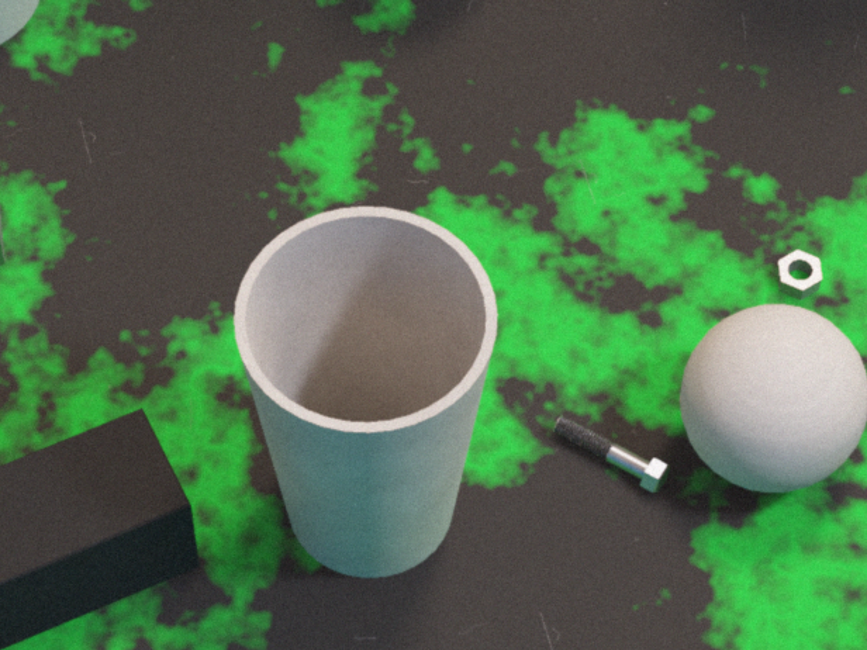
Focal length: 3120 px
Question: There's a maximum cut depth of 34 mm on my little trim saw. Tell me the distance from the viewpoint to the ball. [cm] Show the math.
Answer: Real size: about 5.6 cm
Endpoints: (707, 332), (841, 465)
Apparent size = sqrt((841 - 707)^2 + (465 - 332)^2) = 189 px
Depth = focal length * real size / apparent size = 3120 * 5.6 / 189 = 92.4 cm
